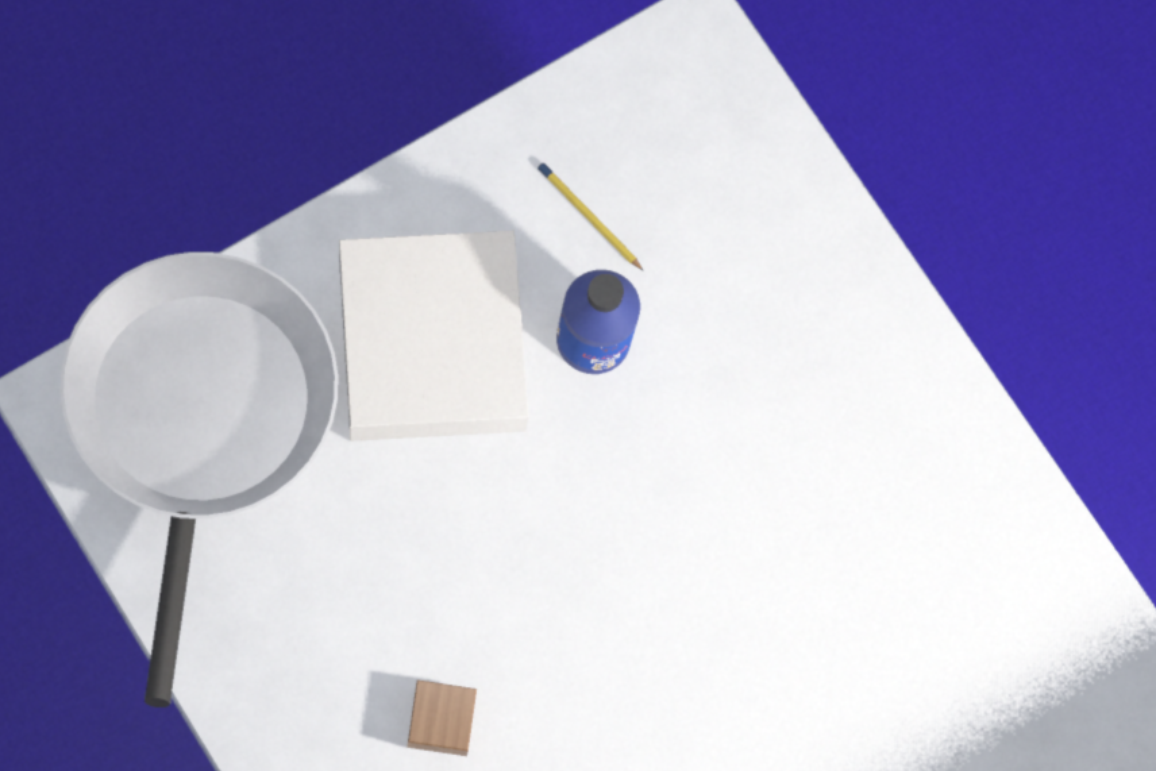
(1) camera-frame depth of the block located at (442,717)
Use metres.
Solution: roughly 2.79 m
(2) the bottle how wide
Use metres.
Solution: roughly 0.06 m
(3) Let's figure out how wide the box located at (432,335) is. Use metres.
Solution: roughly 0.15 m
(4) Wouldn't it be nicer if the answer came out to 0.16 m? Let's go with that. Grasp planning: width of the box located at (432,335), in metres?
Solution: roughly 0.15 m
